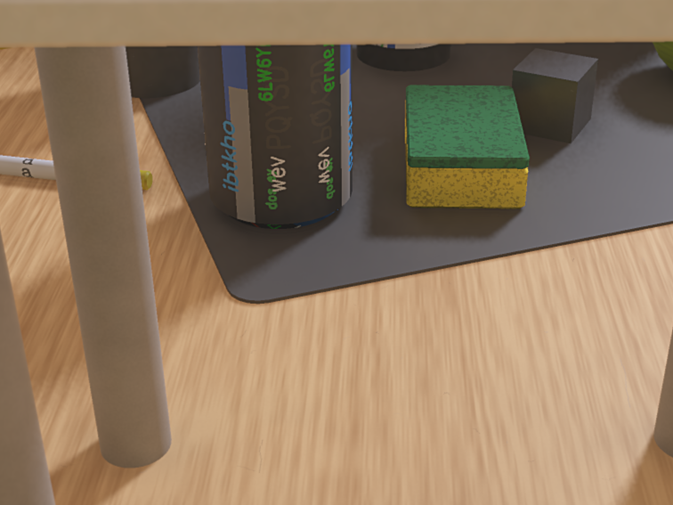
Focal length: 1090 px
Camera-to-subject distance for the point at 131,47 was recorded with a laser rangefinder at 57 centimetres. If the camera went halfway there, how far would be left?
28.5 centimetres
